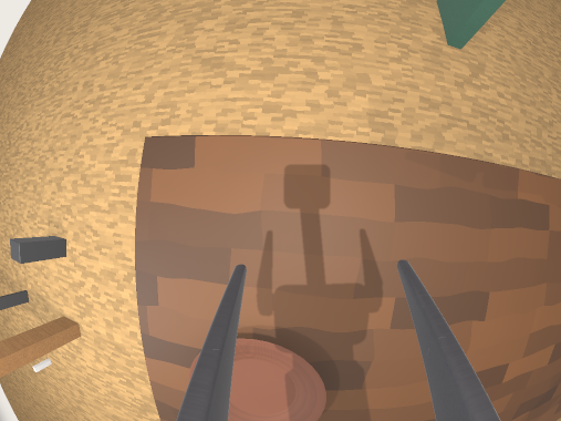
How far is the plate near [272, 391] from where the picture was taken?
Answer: I'd say 11.5 in.
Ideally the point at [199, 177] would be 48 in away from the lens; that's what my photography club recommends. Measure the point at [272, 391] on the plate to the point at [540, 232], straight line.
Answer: About 19.2 in, straight-line.
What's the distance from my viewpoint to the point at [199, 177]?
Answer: I'd estimate 12.2 in.
